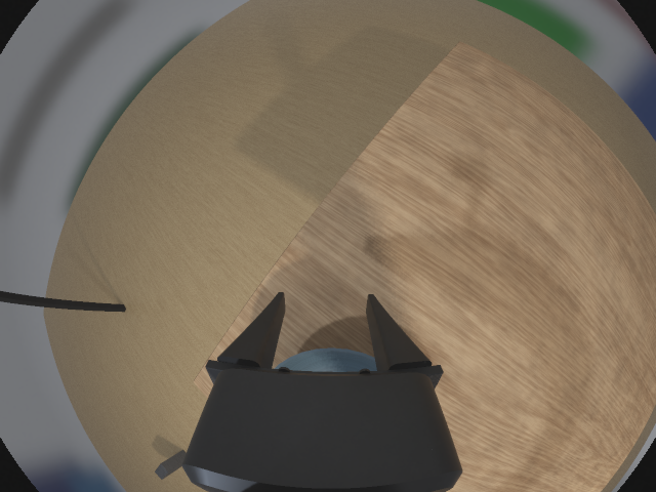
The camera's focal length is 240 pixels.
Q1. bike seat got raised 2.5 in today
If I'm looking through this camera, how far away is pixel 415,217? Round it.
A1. 12 in

